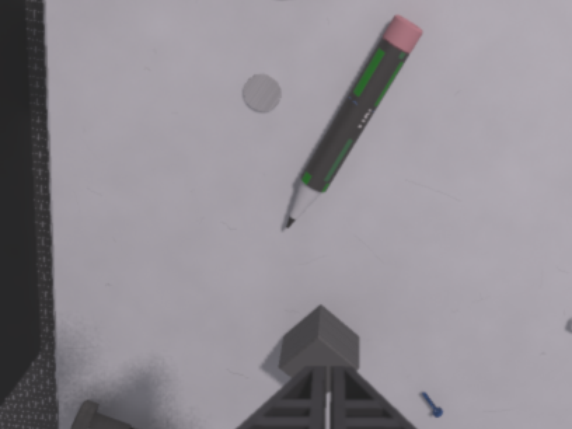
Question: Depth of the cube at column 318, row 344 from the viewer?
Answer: It's 35.1cm away.

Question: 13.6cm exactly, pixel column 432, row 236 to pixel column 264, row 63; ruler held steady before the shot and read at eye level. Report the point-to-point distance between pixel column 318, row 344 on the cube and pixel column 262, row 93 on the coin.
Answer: 14.4cm

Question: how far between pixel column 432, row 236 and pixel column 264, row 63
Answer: I get 13.6cm.

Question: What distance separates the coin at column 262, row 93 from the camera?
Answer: 32.5cm.

